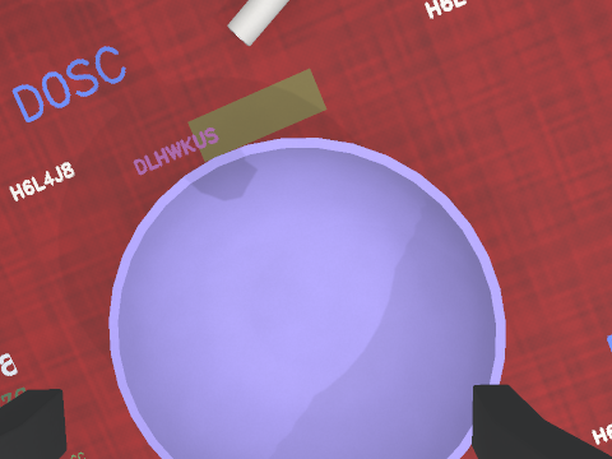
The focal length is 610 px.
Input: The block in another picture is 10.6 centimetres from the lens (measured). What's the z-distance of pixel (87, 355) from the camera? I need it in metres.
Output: Pixel (87, 355) sits about 0.247 m away.
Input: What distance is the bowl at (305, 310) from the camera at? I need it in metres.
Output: Maybe 0.232 m.
